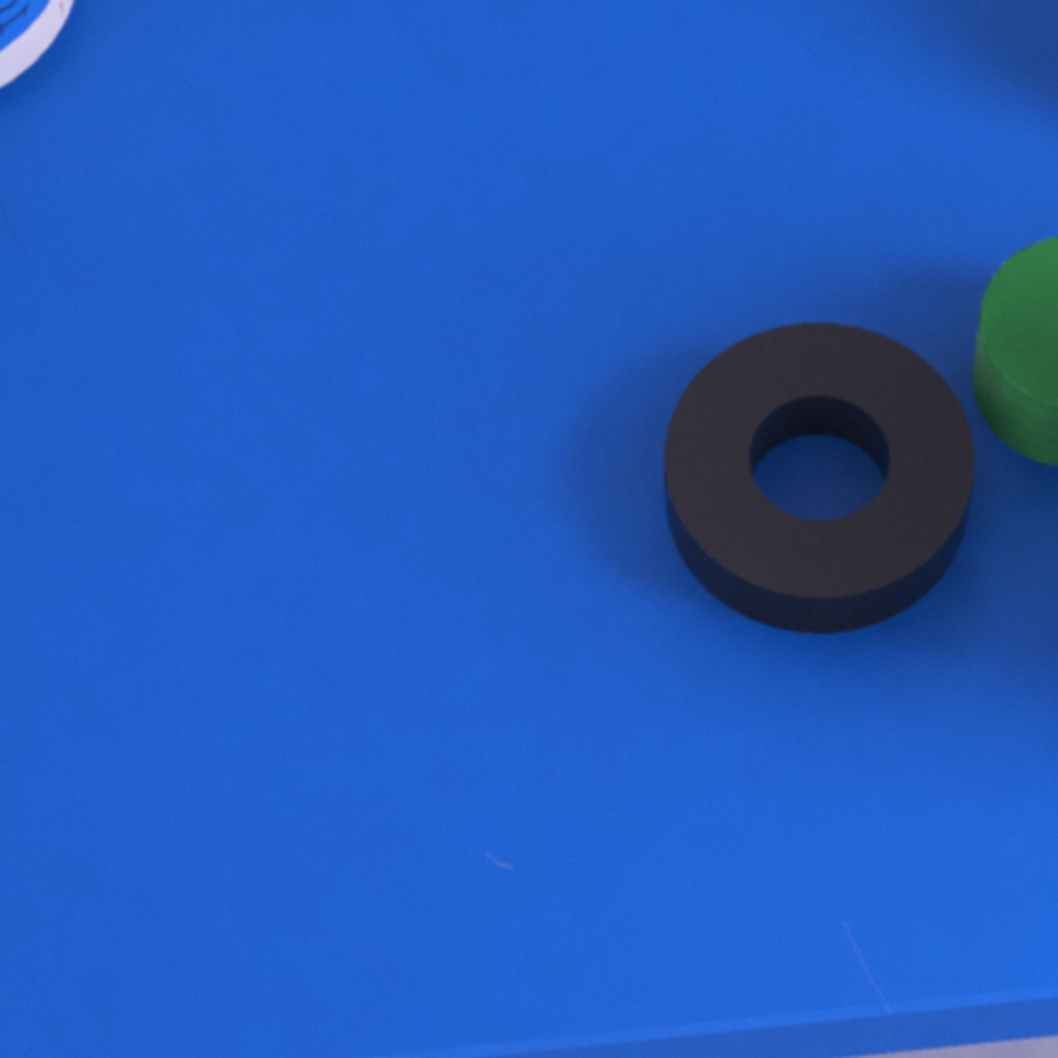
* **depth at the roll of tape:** 0.898 m
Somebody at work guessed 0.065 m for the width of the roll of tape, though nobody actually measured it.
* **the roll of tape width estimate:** 0.07 m
